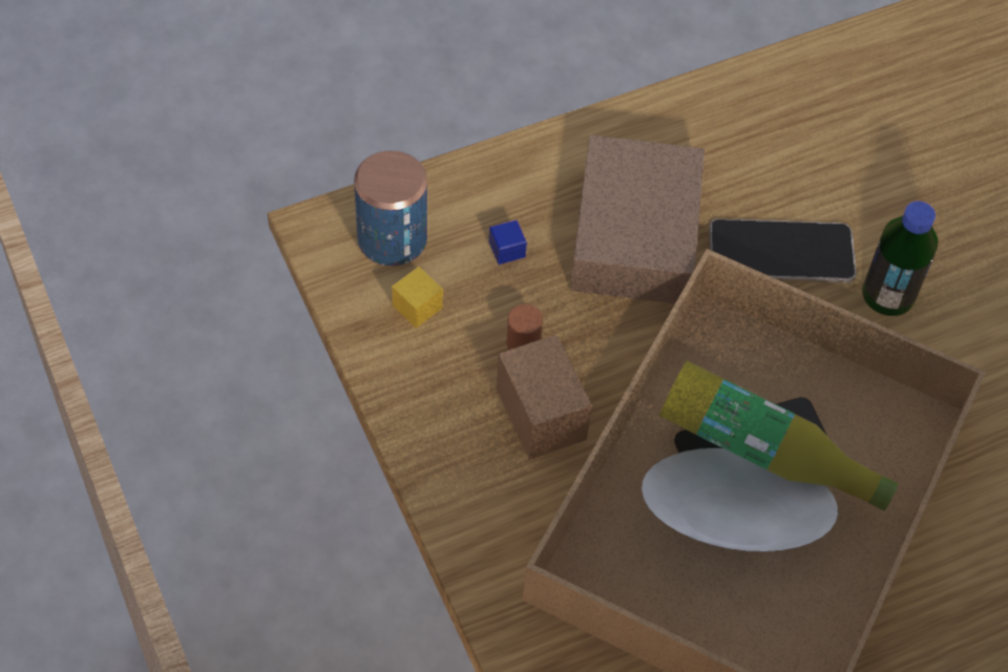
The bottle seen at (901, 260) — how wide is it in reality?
0.2 ft
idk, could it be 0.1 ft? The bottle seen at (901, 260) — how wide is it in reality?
0.2 ft
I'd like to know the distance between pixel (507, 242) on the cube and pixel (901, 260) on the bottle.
1.3 ft
